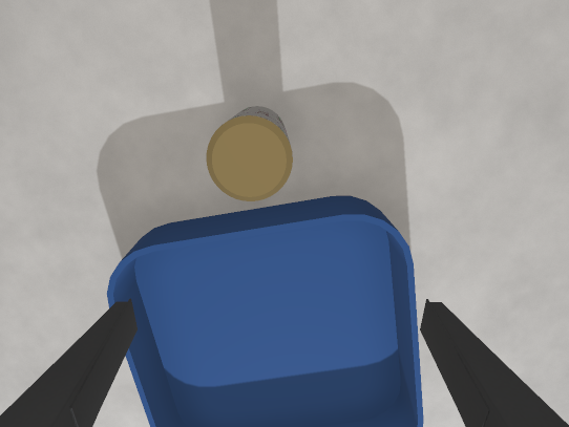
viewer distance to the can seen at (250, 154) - 22.6 cm
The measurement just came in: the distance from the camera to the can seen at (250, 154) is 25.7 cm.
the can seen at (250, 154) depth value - 25.7 cm
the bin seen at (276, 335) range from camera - 47.8 cm
